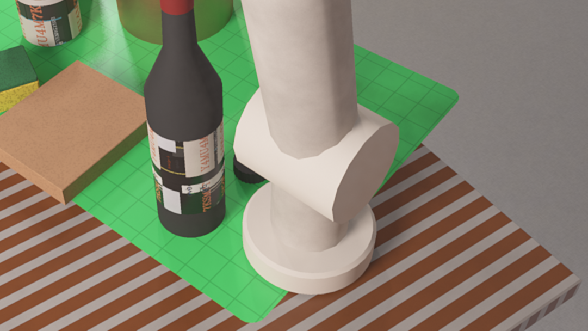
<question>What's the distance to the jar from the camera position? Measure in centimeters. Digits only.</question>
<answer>107.9</answer>
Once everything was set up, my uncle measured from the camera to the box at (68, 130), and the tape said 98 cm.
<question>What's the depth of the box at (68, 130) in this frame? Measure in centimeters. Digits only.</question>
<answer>98</answer>
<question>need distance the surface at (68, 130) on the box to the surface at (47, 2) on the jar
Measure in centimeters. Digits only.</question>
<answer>19.8</answer>
